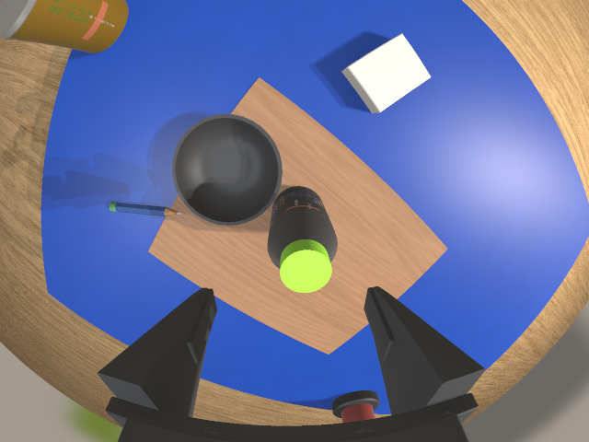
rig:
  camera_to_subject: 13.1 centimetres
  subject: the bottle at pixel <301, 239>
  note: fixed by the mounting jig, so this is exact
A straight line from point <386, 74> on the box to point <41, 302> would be 224 centimetres long.
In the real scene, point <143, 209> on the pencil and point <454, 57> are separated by 30.5 centimetres, point to point.
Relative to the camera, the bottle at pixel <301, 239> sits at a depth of 13.1 centimetres.
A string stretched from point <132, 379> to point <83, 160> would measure 24.1 centimetres.
